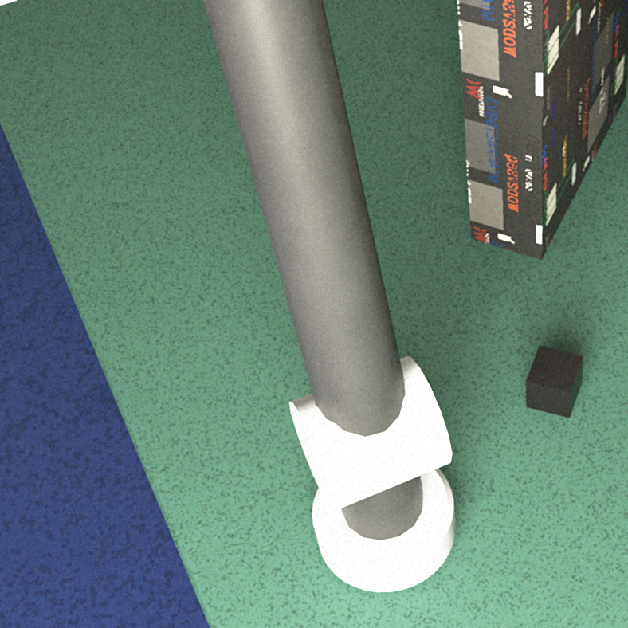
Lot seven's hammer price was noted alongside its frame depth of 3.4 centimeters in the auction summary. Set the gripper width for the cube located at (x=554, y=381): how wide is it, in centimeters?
Approx. 3.5 centimeters.
